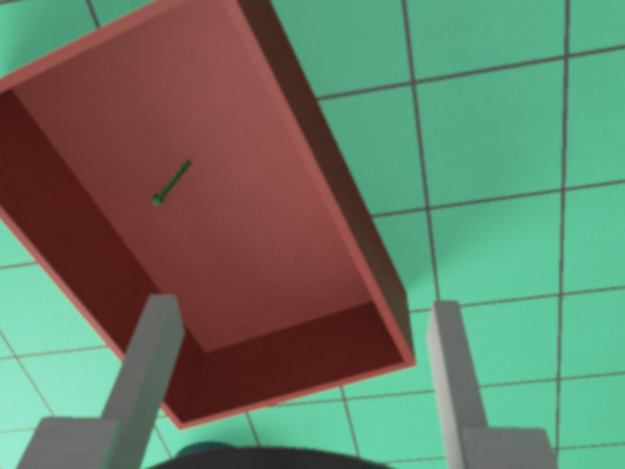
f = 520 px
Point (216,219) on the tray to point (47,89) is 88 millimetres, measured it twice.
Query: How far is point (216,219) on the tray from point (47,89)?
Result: The vector from point (216,219) on the tray to point (47,89) has a length of 88 millimetres.
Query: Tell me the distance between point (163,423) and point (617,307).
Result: A straight line from point (163,423) to point (617,307) would be 262 millimetres long.
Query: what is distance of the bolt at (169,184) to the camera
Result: The bolt at (169,184) is at a depth of 229 millimetres.
